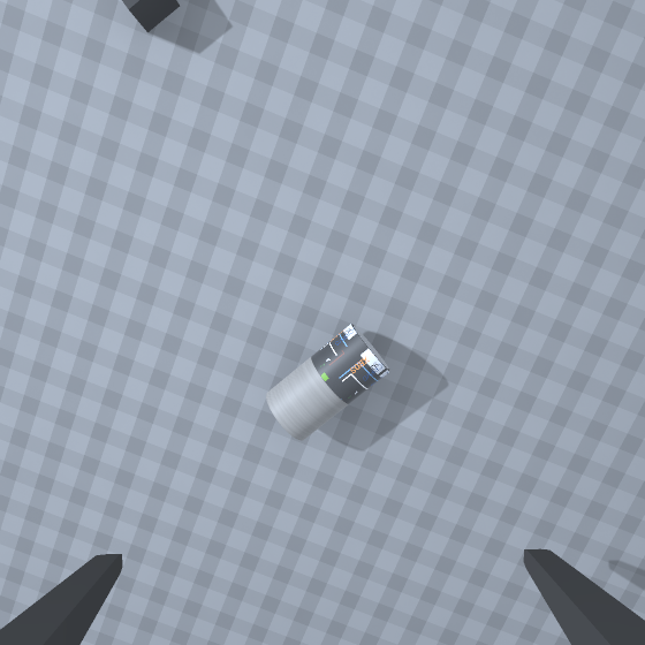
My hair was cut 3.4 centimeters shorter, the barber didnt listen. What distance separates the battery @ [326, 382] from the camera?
22.4 centimeters.

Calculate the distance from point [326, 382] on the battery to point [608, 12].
23.8 centimeters.

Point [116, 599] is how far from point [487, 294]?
29.9 centimeters.

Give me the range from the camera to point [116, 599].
28.2 centimeters.

